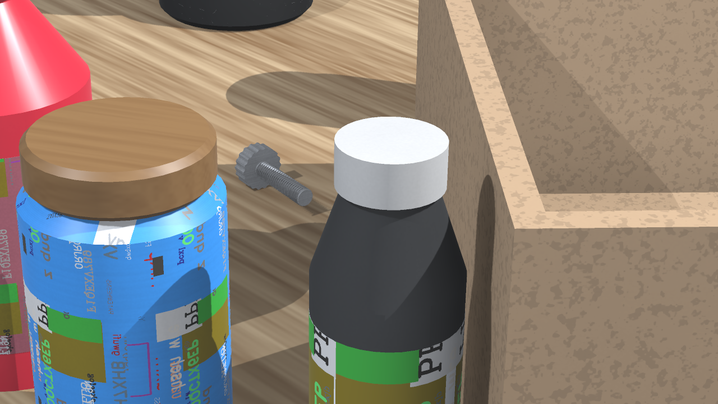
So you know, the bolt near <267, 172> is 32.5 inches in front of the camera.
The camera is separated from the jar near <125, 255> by 20.9 inches.
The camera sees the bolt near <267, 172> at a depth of 32.5 inches.
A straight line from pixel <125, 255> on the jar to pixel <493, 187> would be 5.2 inches long.
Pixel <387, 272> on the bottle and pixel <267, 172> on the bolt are 13.1 inches apart.
